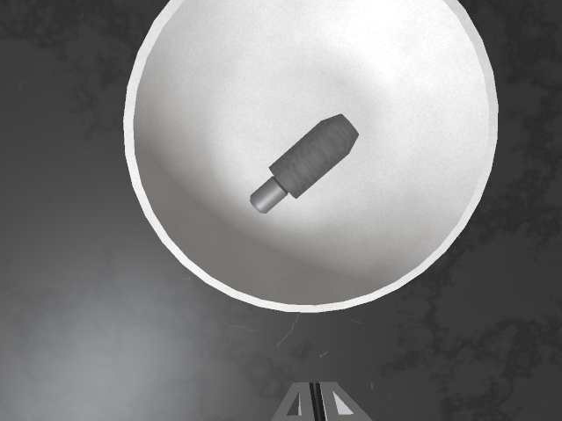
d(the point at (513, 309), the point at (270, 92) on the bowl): 0.147 m
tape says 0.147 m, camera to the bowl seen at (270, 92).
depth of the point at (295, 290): 0.146 m
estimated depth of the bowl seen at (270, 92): 0.147 m
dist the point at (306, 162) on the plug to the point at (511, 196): 0.093 m
